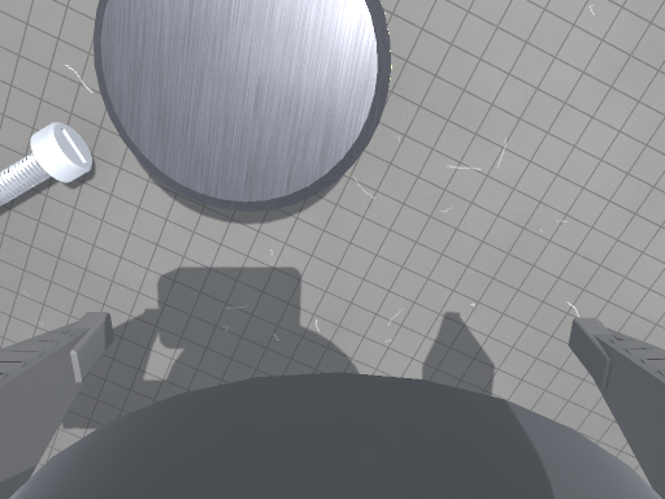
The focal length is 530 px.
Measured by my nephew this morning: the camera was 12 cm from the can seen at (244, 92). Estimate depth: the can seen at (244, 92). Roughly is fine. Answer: 12 cm.
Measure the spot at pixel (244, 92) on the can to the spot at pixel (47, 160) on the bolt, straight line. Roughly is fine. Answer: Approximately 6 cm.
